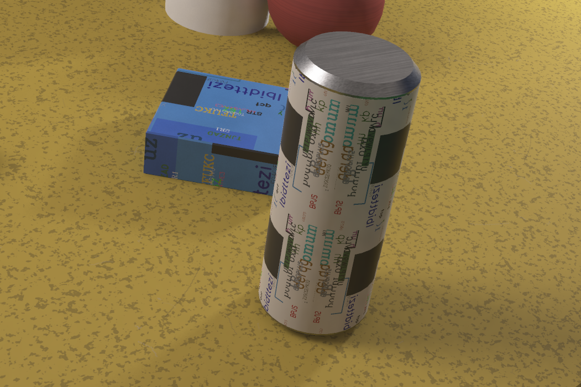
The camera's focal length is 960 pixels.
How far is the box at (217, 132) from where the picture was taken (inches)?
20.6 inches
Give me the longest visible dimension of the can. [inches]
5.5 inches
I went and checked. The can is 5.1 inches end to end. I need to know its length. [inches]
5.1 inches
